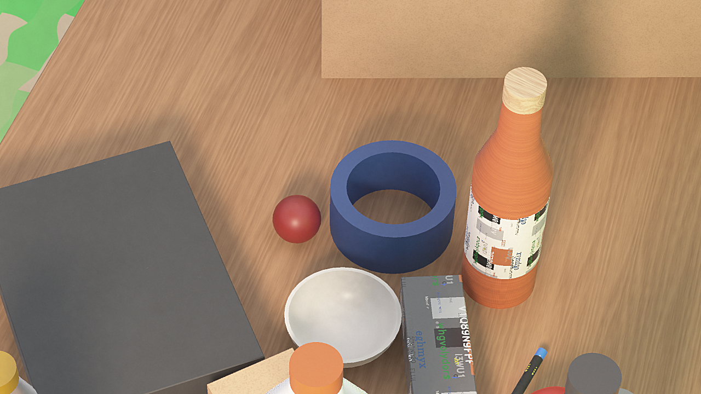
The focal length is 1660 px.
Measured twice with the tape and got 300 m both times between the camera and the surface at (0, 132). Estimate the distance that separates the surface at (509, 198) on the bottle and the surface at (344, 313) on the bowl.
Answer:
approx 0.18 m
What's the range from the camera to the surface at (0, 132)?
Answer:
300 m can't be right. It looks like about 2.65 m.
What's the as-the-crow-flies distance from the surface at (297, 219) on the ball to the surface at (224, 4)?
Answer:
That's roughly 0.3 m.
